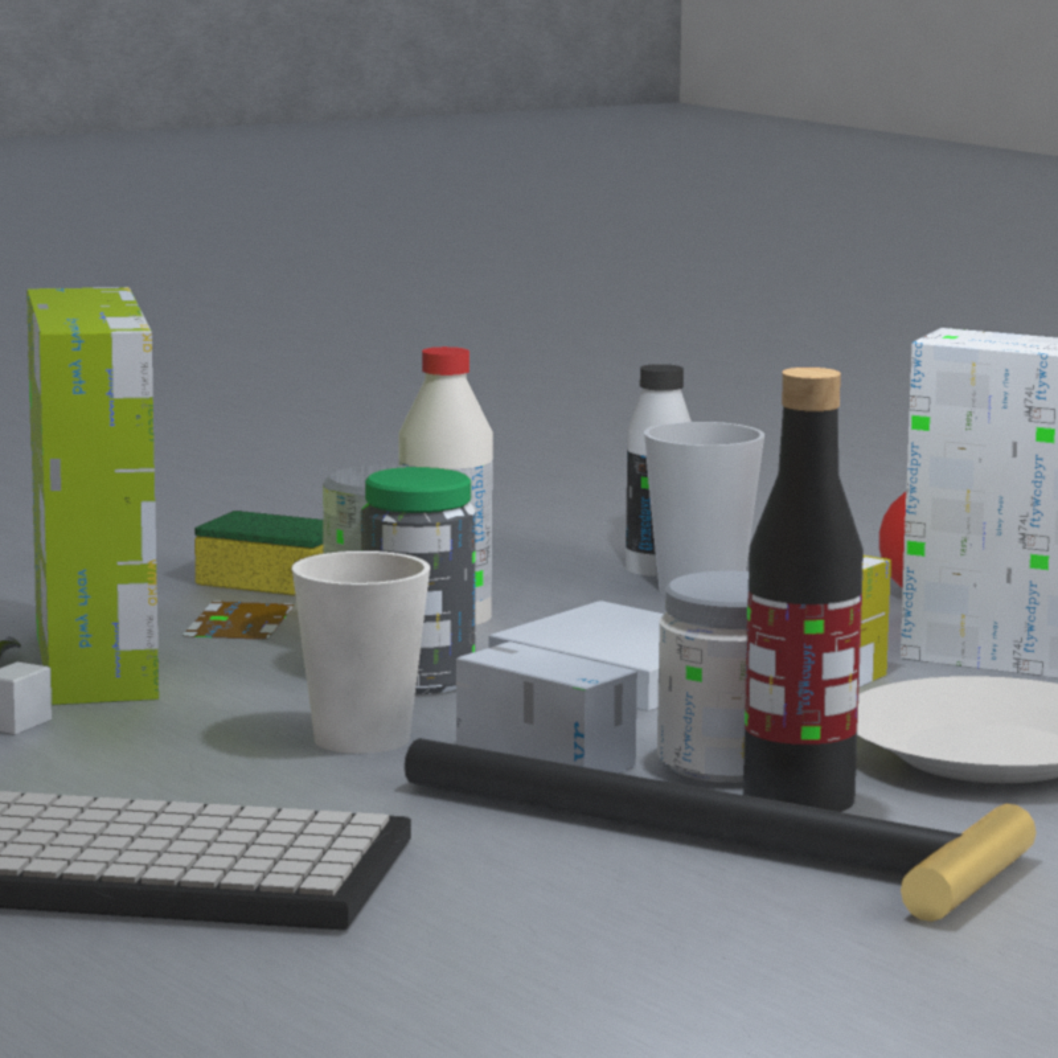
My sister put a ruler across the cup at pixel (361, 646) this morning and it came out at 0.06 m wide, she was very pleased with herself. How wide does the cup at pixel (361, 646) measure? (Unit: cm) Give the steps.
Real span = 6.0 cm (given)
There's nothing to calculate: the width is 6.0 cm.
